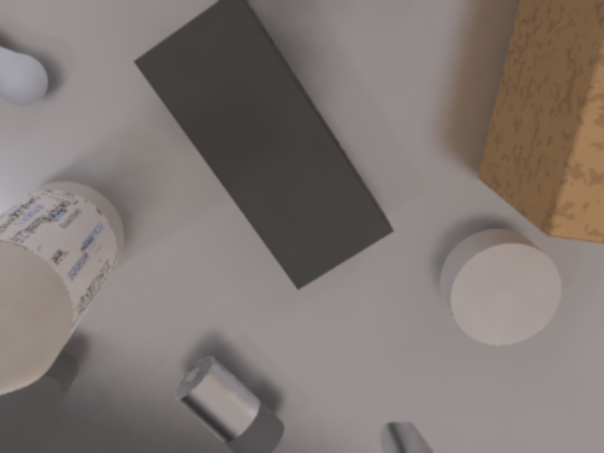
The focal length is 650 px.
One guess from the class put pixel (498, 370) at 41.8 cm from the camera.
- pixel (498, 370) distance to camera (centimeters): 32.5
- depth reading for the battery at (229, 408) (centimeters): 29.9
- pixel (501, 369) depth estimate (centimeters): 32.5
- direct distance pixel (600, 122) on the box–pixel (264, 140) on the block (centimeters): 12.1
